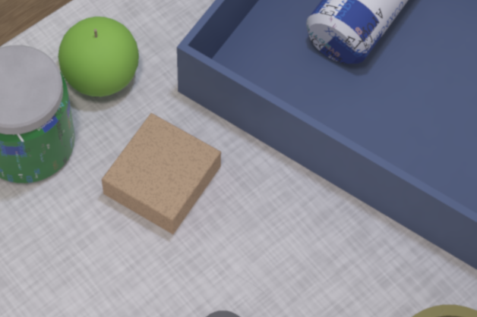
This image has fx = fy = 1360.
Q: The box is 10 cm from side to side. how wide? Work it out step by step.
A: Actual size: about 10.0 cm (given)
There's nothing to calculate: the width is 10.0 cm.
